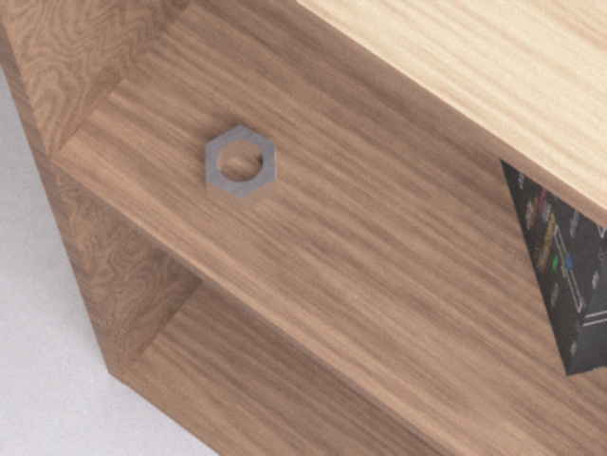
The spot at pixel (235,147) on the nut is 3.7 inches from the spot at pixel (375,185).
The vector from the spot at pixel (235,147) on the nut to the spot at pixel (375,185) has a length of 3.7 inches.
